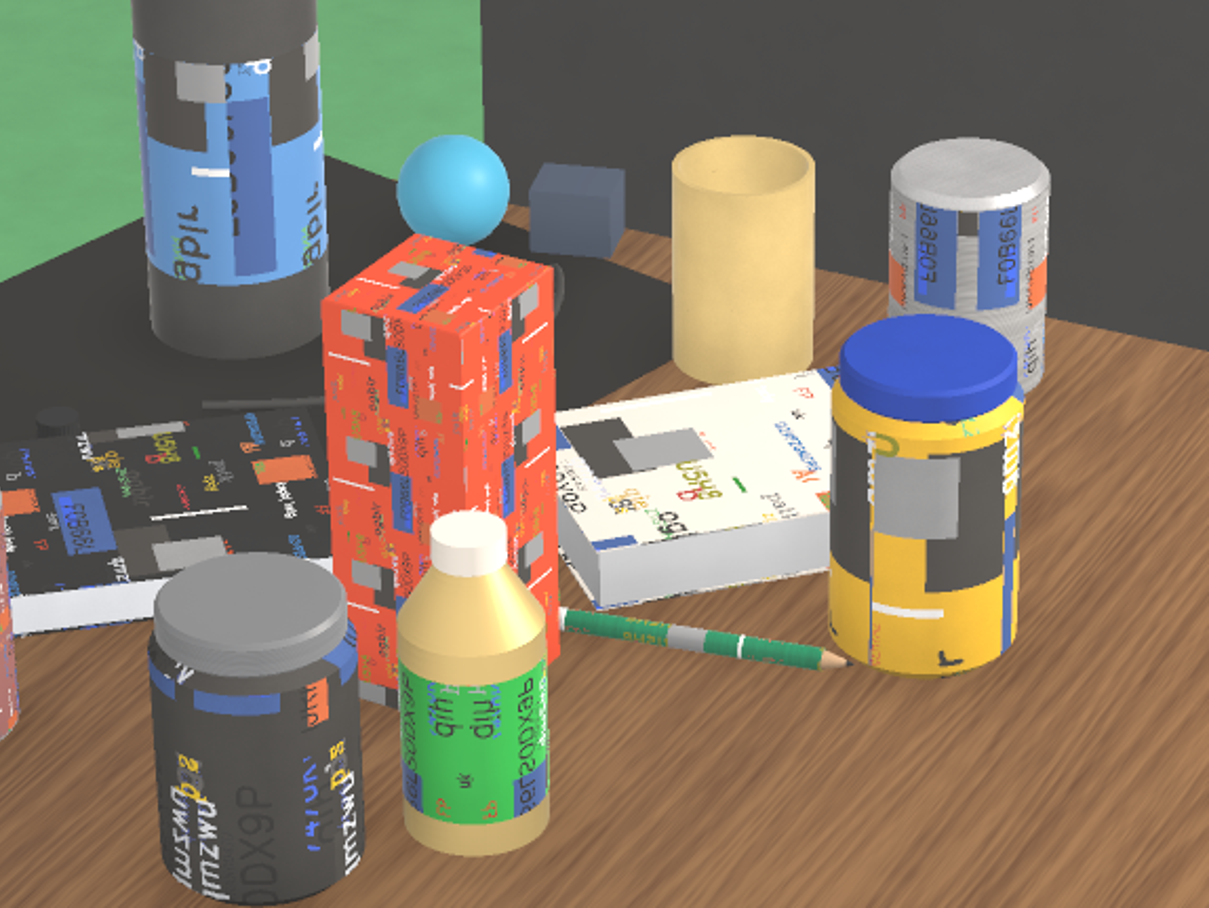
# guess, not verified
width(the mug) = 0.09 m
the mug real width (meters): 0.07
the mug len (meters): 0.12
